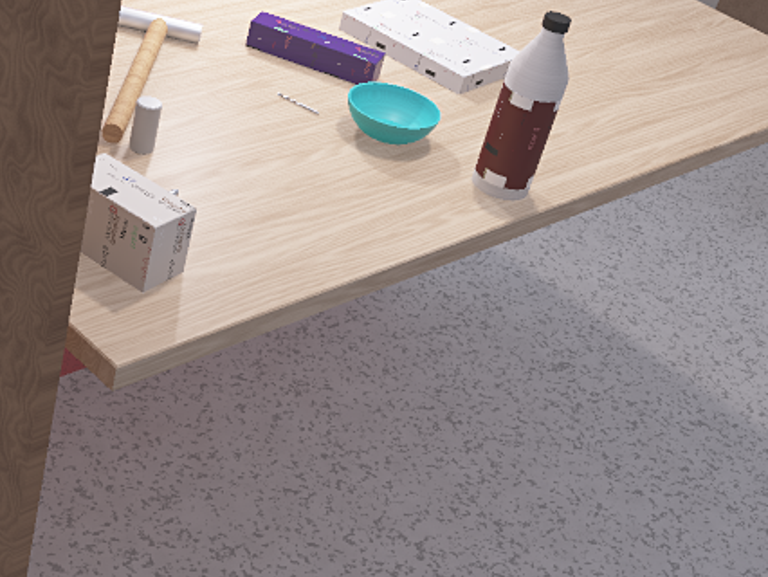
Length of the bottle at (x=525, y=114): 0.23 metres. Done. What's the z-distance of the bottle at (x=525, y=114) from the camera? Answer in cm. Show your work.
True size ≈ 23.0 cm (your figure)
Edges: (497, 198), (558, 13)
Size in pixels = √((558 - 497)² + (198 - 13)²) = 195 px
Focal length ≈ 1440 px
Distance = focal length × true size / size in pixels = 1440 × 23.0 / 195 = 169.8 cm
